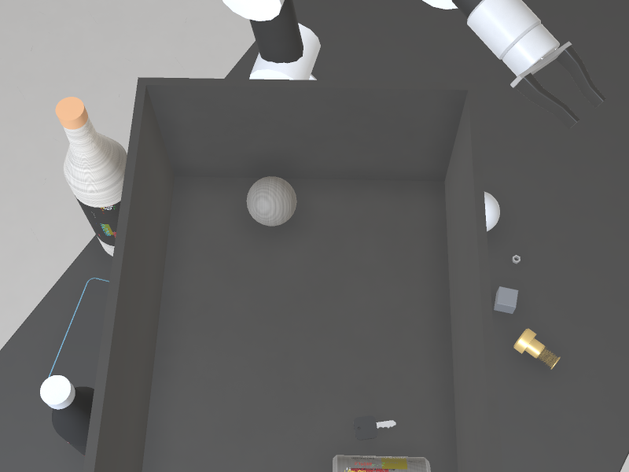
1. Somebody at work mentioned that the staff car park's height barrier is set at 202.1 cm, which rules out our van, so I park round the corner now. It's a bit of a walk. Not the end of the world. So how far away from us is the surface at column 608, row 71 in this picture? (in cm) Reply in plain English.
Close to 128.7 centimetres.
